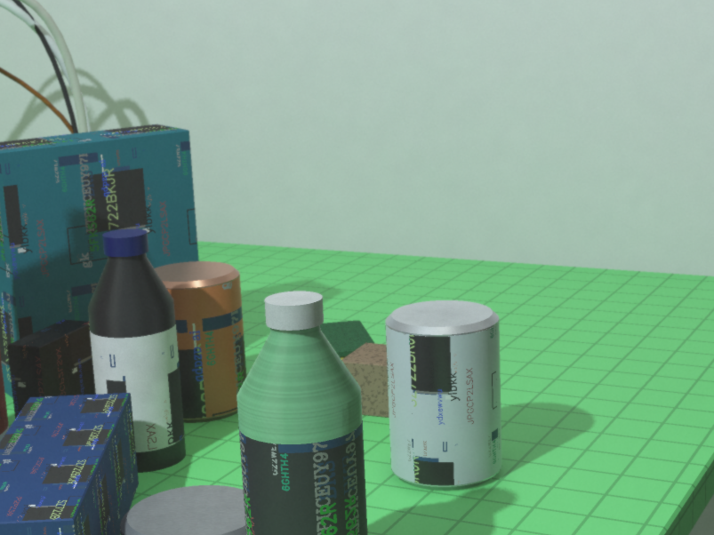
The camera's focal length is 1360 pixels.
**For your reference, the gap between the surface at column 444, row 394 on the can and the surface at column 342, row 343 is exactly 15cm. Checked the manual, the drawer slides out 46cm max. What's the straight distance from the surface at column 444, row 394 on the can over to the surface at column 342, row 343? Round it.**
15cm

